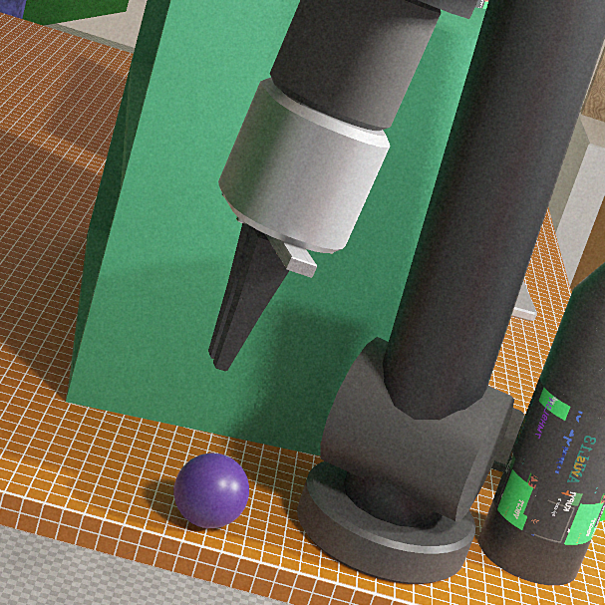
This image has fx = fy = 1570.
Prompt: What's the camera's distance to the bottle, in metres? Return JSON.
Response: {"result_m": 1.225}

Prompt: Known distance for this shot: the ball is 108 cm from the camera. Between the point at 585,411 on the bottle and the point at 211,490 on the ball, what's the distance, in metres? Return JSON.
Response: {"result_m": 0.273}

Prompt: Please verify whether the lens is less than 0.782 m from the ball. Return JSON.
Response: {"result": false}

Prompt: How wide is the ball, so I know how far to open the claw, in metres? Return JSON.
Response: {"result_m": 0.051}

